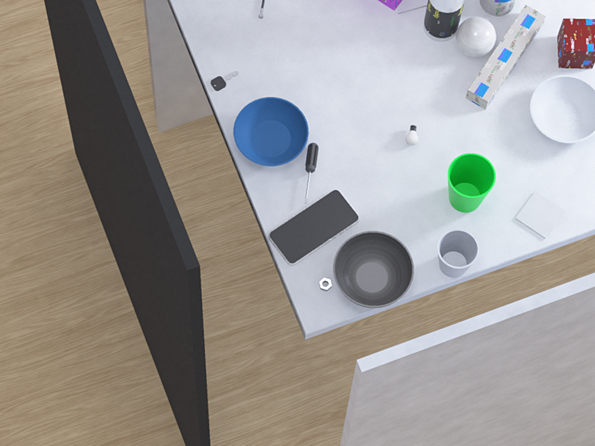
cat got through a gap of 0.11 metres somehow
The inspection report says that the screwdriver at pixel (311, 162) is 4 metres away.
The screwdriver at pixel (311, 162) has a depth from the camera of 4 metres.
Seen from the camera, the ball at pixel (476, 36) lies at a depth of 4.05 metres.
